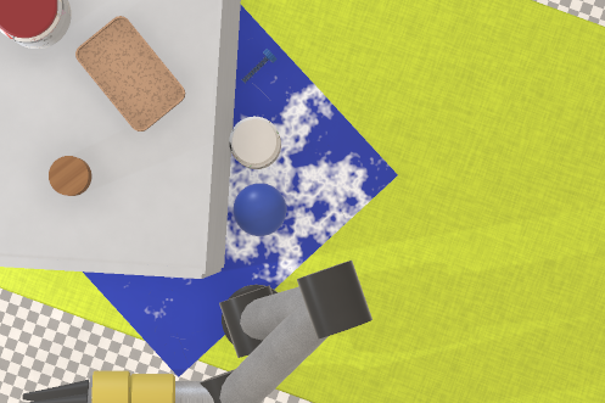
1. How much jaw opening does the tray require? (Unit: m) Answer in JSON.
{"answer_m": 0.07}
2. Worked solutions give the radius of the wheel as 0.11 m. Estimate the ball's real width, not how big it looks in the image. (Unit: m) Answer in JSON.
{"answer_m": 0.06}
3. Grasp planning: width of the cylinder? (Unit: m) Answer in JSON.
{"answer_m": 0.04}
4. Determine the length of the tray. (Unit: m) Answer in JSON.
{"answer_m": 0.11}
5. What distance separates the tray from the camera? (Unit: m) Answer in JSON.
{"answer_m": 2.63}
